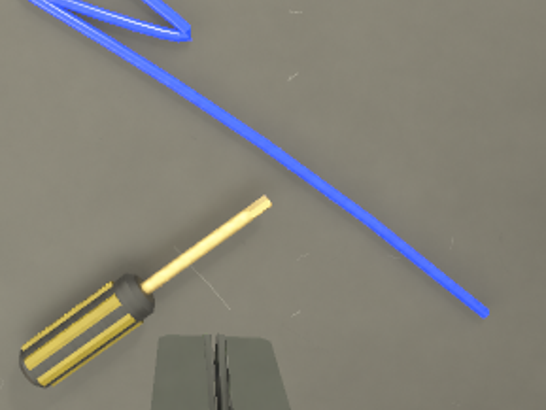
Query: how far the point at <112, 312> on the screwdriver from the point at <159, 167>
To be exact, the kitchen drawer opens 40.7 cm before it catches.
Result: 6.8 cm.
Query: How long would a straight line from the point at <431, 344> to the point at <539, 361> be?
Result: 5.3 cm.
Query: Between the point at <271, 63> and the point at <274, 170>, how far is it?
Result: 4.8 cm.
